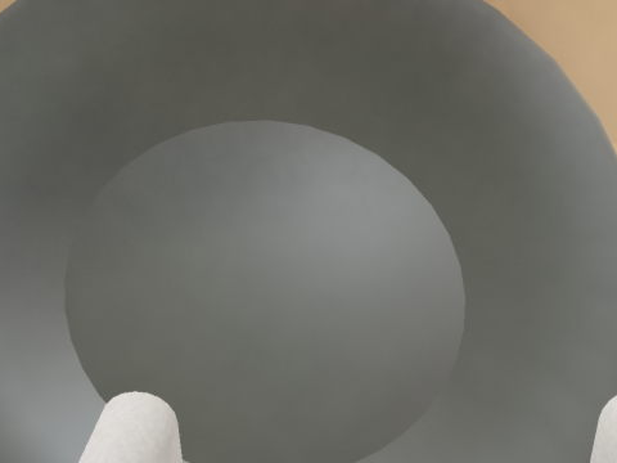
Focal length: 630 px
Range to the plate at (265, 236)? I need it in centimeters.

I'd estimate 19.5 cm.

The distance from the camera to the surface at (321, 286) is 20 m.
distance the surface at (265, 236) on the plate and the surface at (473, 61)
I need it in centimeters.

Estimated: 7.9 cm.

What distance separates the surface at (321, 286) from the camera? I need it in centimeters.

I think there's been a mix-up: it looks like 20 cm, not 20 m.

